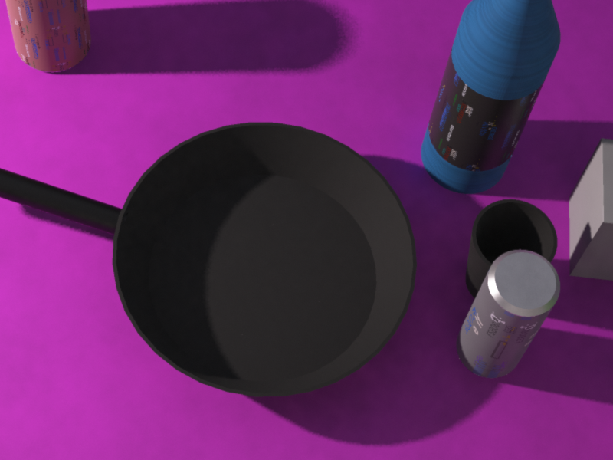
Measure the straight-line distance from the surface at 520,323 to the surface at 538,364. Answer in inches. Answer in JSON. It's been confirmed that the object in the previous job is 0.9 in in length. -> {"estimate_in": 4.9}
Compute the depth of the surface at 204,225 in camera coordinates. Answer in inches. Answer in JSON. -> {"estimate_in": 42.5}
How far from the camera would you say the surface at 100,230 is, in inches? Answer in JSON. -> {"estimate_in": 40.9}
